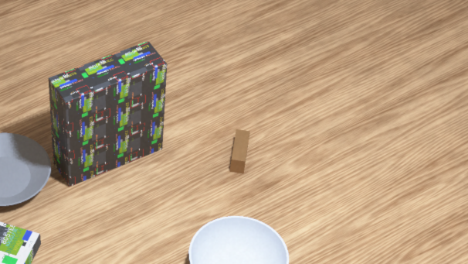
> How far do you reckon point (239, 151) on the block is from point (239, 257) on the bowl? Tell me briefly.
Around 0.2 m, point to point.
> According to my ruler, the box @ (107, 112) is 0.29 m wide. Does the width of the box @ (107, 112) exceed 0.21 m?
Yep
